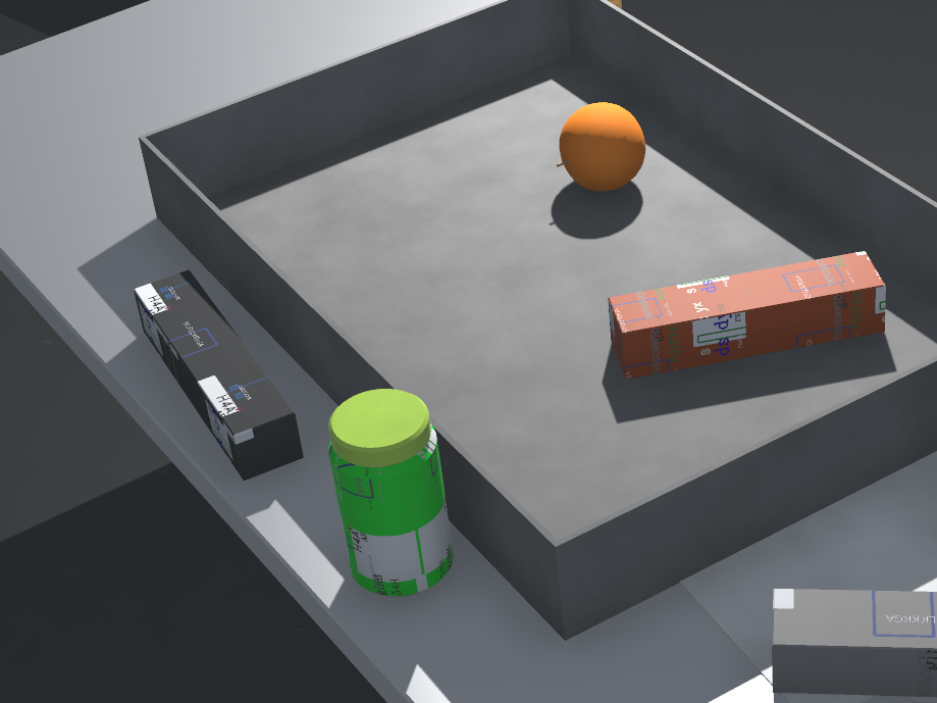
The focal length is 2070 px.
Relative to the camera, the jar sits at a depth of 4 feet.
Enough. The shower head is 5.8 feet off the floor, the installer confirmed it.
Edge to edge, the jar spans 0.2 feet.
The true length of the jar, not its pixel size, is 0.4 feet.
